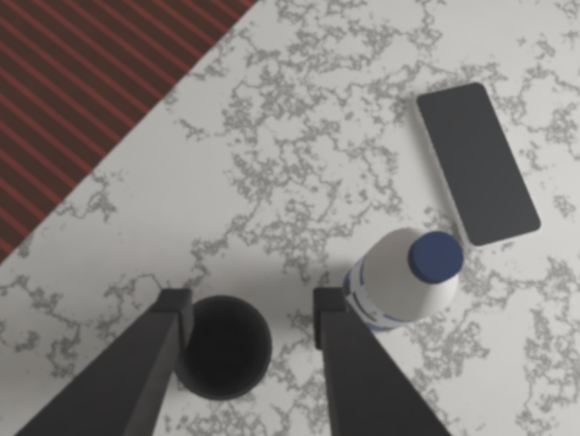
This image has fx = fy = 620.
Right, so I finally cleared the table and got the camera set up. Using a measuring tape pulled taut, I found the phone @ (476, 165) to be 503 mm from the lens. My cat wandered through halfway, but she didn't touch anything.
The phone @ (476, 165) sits 503 mm from the camera.
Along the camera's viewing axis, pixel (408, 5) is 546 mm out.
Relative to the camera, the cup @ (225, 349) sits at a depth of 447 mm.
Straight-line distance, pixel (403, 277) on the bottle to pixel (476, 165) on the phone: 193 mm.
